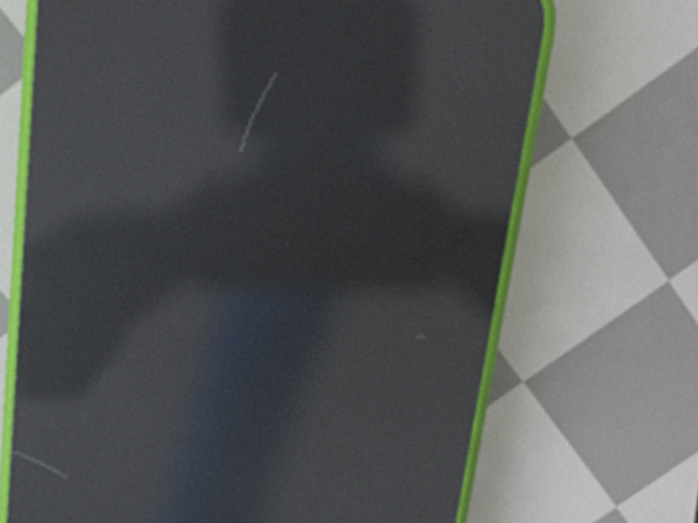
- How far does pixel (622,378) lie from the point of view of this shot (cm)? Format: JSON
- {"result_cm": 12.5}
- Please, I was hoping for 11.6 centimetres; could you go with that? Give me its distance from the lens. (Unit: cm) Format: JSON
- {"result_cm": 12.5}
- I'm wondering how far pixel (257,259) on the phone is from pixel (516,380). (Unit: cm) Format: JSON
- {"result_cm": 4.5}
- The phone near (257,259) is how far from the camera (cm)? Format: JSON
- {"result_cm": 11}
